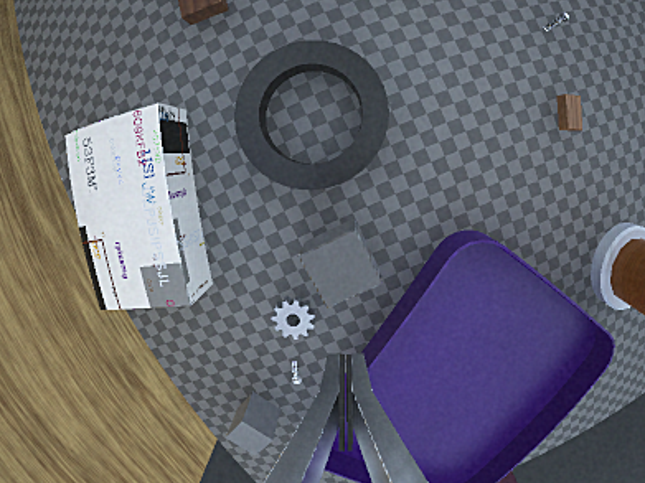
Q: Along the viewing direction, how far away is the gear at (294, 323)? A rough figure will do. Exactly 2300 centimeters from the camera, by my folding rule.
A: That 2300 centimeters doesn't fit this picture. I'd estimate 30 centimeters.
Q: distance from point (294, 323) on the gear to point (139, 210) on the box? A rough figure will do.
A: 16 centimeters
